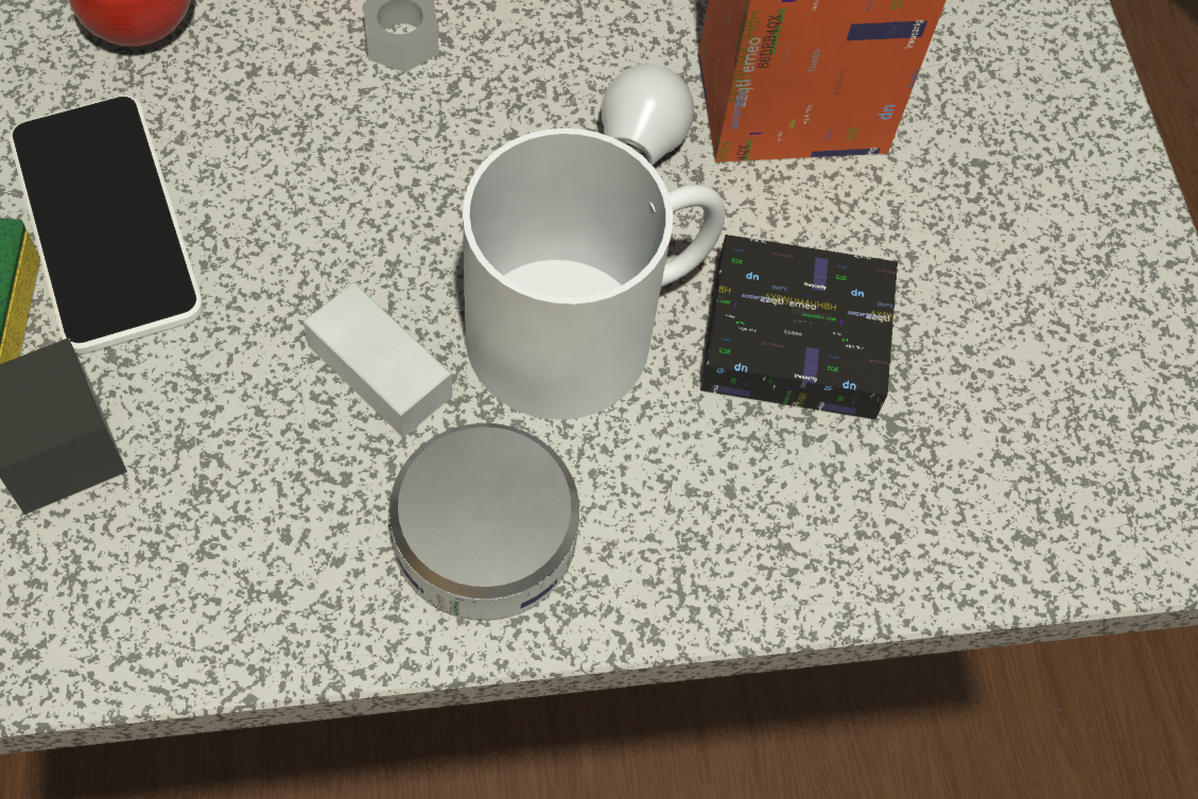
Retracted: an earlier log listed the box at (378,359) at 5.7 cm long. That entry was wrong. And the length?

About 7.4 cm.

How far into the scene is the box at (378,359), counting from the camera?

About 74.4 cm.

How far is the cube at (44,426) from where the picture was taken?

About 69.7 cm.

